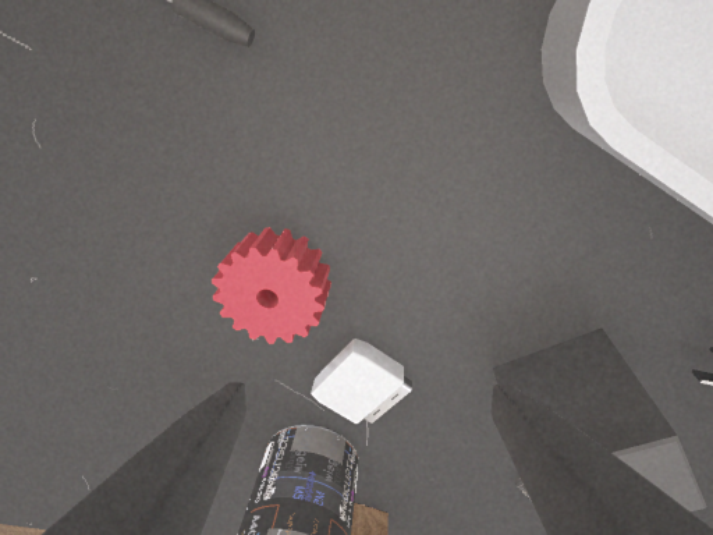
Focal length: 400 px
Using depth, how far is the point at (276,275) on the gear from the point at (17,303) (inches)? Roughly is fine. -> 6 inches
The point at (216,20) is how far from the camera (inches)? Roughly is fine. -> 5 inches
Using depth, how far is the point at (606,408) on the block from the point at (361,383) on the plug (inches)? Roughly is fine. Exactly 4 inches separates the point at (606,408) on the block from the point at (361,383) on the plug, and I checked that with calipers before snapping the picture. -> 4 inches
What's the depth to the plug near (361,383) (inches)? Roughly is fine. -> 8 inches
